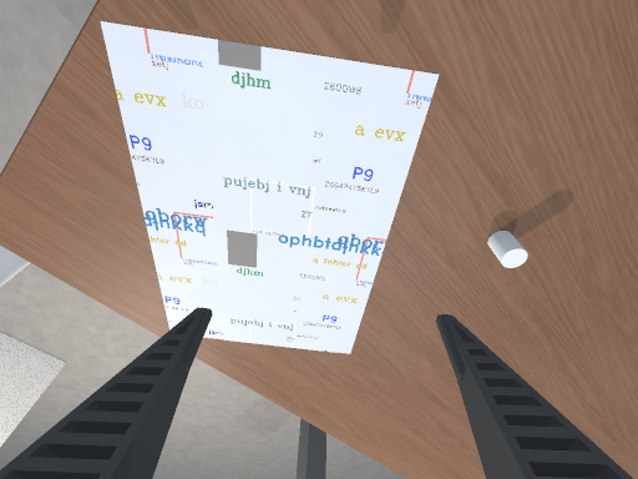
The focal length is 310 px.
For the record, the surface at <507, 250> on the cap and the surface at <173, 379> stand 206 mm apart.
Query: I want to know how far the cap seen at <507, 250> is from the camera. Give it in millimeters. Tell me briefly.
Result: The depth is 205 mm.
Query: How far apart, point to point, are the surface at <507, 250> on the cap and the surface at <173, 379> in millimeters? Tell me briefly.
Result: I'll go with the given 206 mm.
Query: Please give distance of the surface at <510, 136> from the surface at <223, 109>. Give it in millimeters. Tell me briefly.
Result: Straight line: 170 mm.
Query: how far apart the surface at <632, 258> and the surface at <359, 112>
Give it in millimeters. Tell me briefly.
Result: I get 234 mm.
